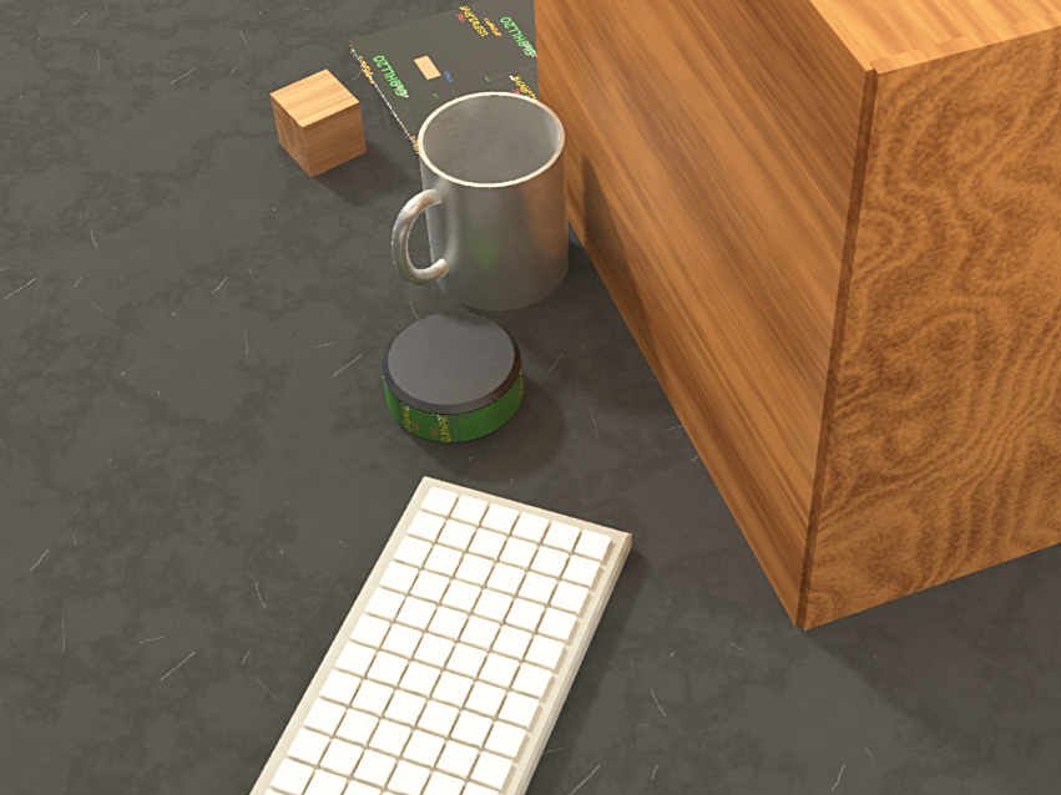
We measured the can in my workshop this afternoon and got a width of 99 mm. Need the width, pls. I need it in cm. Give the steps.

Real size ≈ 9.9 cm (given)
So the width is 9.9 cm.
